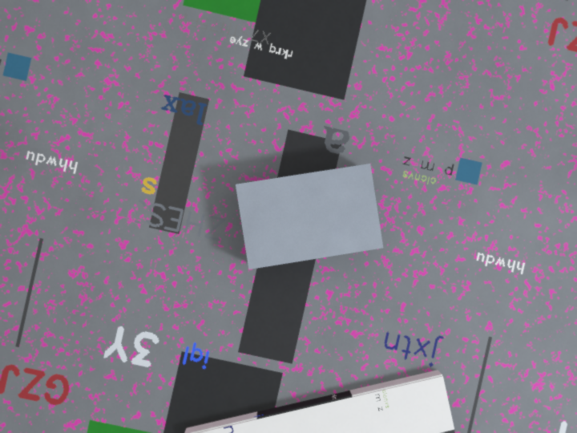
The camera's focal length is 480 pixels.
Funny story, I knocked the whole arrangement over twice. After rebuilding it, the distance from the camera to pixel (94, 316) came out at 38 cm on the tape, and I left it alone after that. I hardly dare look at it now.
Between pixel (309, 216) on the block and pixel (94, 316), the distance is 19 cm.
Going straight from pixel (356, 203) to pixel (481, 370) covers 18 cm.
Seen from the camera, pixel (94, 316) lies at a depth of 38 cm.
